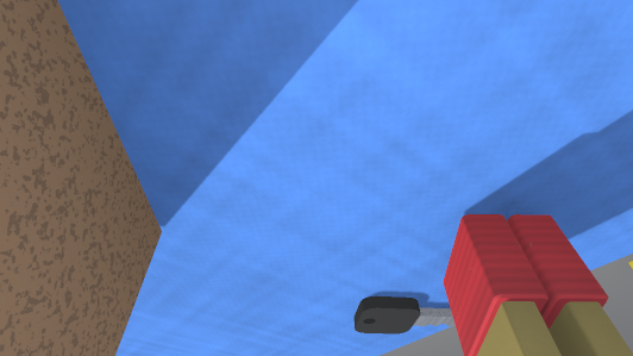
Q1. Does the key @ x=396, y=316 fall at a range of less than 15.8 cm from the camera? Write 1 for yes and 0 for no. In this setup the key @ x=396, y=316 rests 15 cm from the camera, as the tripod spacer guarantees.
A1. 1

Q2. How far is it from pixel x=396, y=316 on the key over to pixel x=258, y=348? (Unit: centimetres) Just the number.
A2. 8

